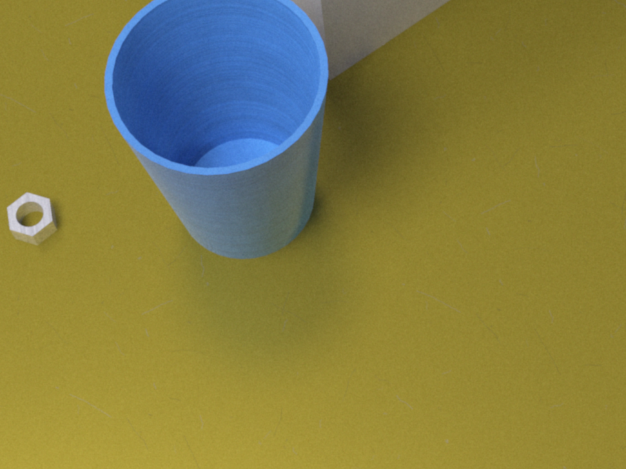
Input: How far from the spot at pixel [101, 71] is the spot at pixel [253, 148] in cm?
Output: 8.7 cm
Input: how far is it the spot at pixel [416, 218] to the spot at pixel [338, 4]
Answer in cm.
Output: 10.1 cm
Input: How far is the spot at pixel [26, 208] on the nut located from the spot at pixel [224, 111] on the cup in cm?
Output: 10 cm
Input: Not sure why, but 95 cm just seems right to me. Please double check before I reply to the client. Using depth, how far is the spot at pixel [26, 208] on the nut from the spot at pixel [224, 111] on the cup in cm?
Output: 10 cm
